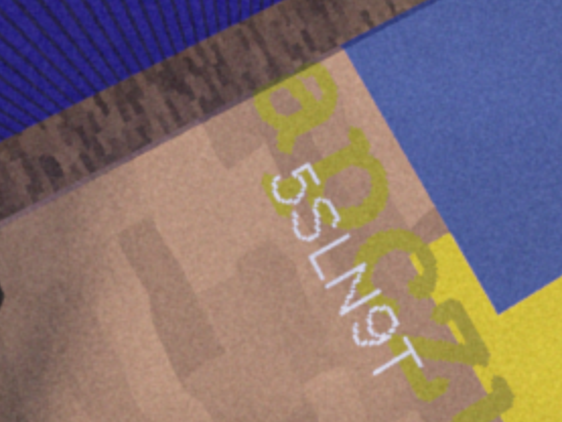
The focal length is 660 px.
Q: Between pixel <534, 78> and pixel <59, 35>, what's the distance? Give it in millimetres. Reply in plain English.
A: It comes to 717 millimetres.
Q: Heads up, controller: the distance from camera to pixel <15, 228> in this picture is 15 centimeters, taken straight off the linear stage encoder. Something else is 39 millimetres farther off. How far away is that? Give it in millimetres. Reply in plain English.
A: It works out to 189 millimetres.
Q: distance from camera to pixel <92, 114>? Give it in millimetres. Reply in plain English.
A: 995 millimetres.
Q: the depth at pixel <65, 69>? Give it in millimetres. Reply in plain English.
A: 860 millimetres.
